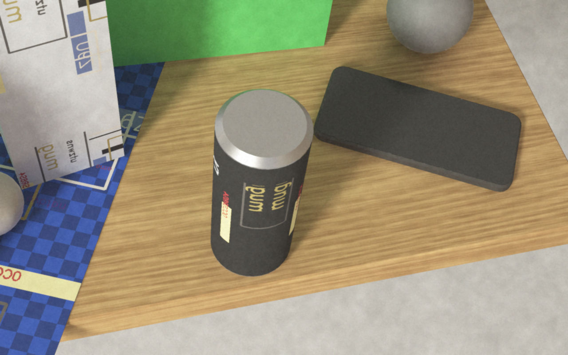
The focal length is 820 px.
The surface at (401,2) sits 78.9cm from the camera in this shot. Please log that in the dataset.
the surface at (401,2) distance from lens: 78.9cm
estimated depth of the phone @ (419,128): 77.6cm
